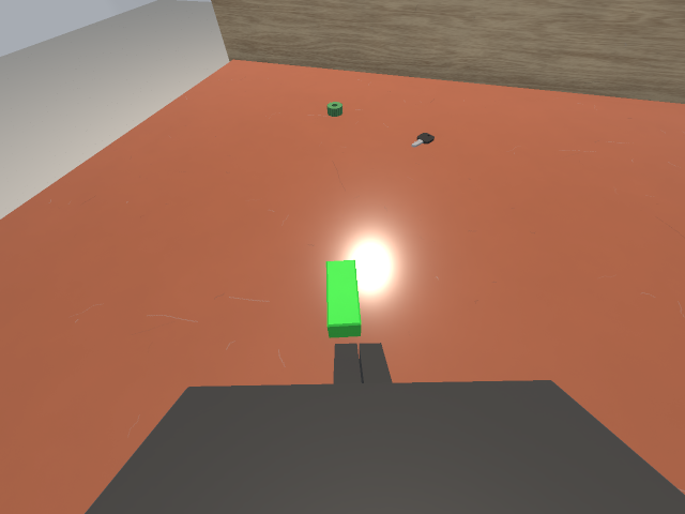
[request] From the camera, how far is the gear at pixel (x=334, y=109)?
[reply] 45.3 cm.
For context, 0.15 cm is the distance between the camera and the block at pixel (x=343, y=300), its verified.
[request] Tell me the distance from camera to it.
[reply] About 22.7 cm, going by the photo. Is 0.15 cm a typo?
